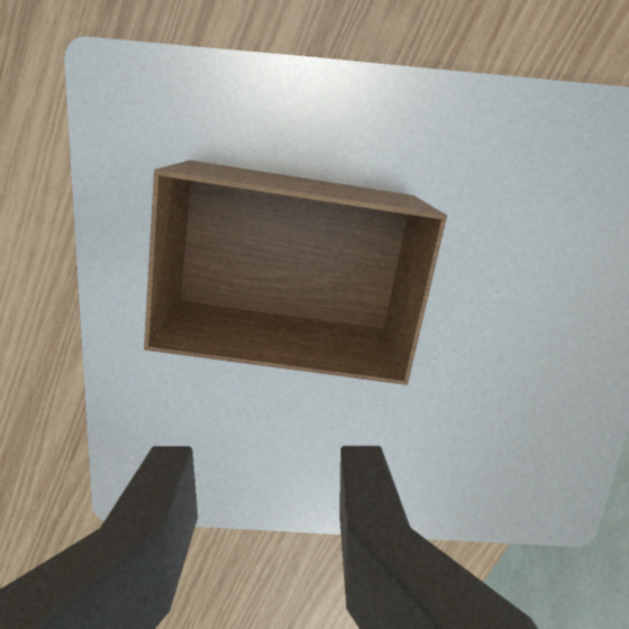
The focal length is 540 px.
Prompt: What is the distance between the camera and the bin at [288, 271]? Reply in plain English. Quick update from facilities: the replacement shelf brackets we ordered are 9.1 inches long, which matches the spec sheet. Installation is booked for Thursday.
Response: 14.3 inches from the camera.

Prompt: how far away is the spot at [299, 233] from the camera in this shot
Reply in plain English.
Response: 14 inches or so.

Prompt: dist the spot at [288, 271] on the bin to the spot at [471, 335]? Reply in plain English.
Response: They're about 5.4 inches apart.

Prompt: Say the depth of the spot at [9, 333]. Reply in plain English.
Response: I'd say 14.9 inches.

